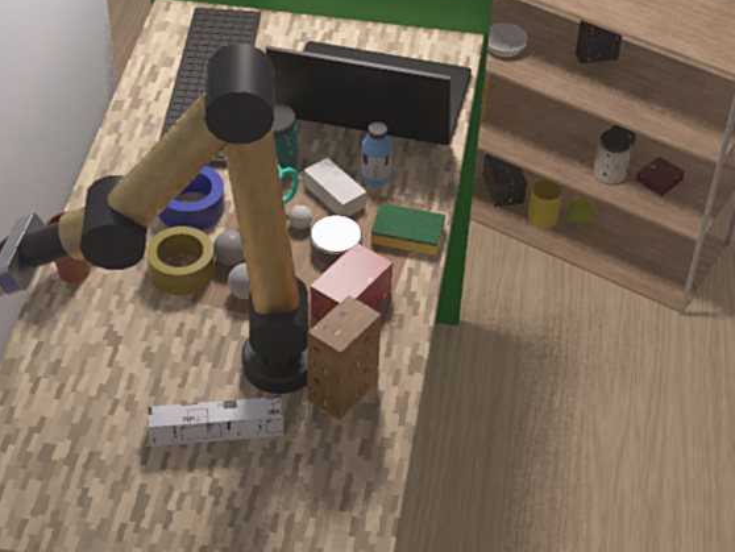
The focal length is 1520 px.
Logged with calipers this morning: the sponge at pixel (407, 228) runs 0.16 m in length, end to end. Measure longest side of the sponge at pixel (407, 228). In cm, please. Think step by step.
True size = 16.0 cm (given)
So the length is 16.0 cm.
